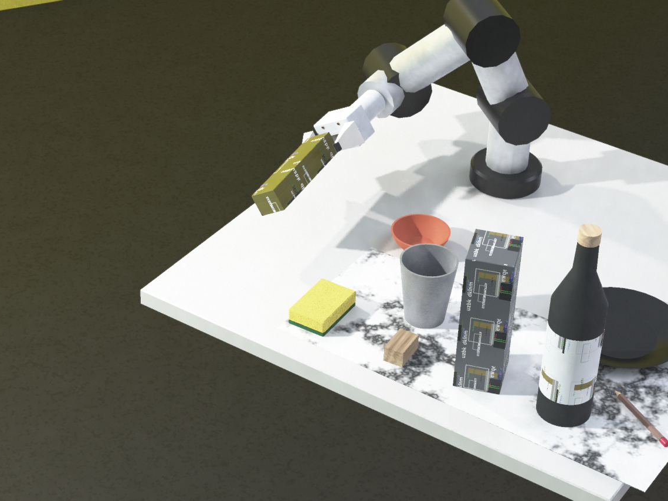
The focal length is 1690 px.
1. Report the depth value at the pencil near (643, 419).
Roughly 2.32 m.
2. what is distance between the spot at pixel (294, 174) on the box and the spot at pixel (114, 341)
Roughly 1.37 m.
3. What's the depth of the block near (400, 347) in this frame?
Roughly 2.4 m.
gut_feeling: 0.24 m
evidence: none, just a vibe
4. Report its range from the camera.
Roughly 2.4 m.
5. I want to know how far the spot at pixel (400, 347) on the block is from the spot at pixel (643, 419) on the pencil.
Roughly 0.35 m.
